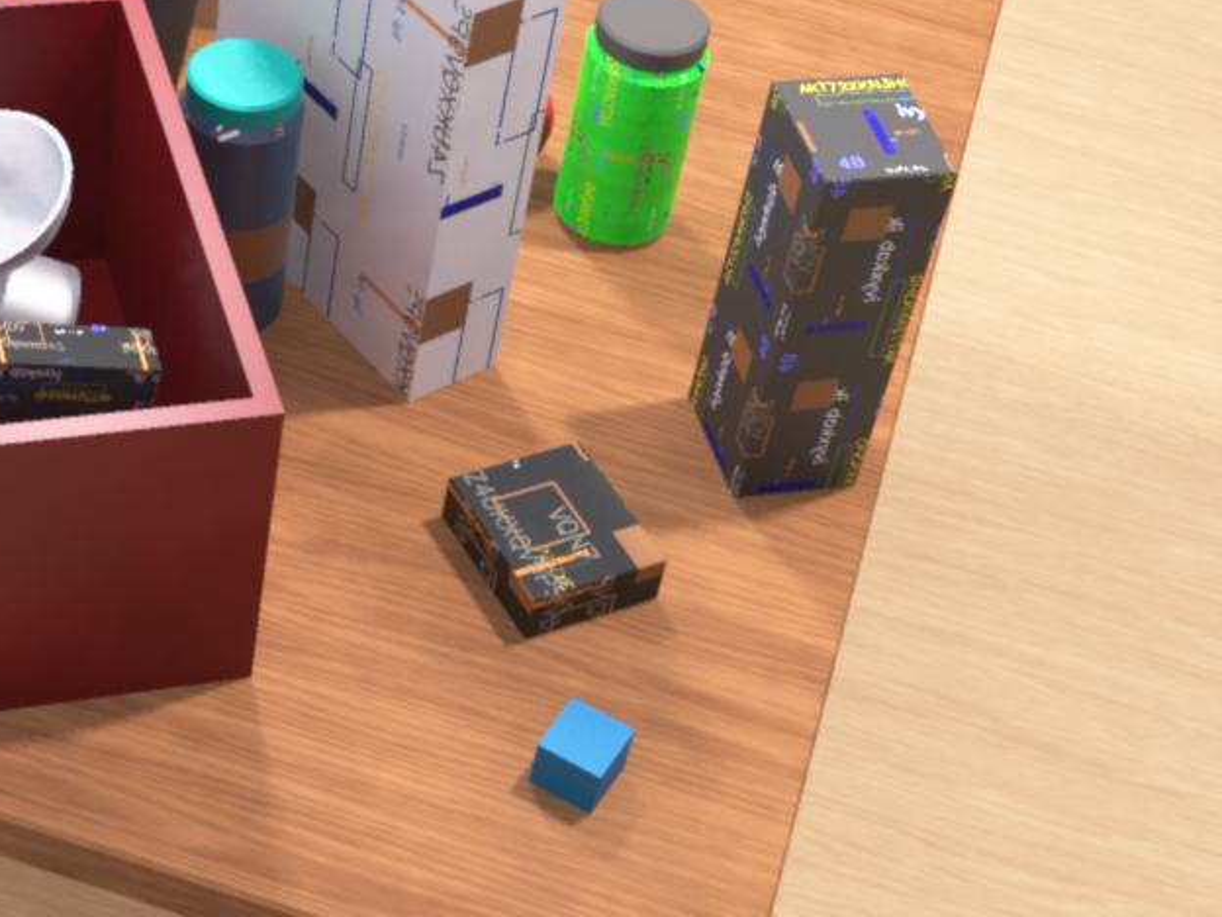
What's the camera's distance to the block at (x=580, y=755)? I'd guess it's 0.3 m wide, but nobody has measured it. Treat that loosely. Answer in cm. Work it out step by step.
Physical size ≈ 3.6 cm
Opposite edges: (544, 736), (617, 775)
Size in pixels = √((617 − 544)² + (775 − 736)²) = 83 px
Focal length ≈ 2770 px
Depth = focal length × physical size / size in pixels = 2770 × 3.6 / 83 = 120.1 cm
